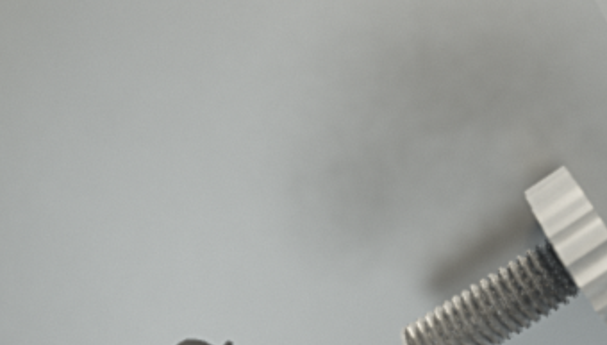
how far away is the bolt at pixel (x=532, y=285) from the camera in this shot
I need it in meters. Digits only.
0.111
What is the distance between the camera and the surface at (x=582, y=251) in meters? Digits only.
0.096
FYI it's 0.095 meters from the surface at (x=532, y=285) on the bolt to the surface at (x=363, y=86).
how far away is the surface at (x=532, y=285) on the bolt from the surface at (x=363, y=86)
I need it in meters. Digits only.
0.095
